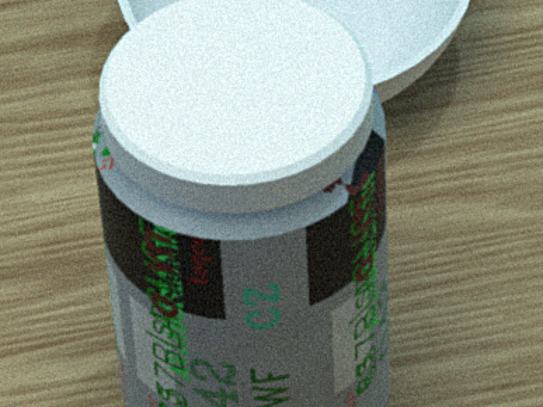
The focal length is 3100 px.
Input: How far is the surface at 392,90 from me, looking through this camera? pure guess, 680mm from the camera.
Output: about 981mm
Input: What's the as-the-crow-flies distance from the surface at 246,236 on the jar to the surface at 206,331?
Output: about 42mm
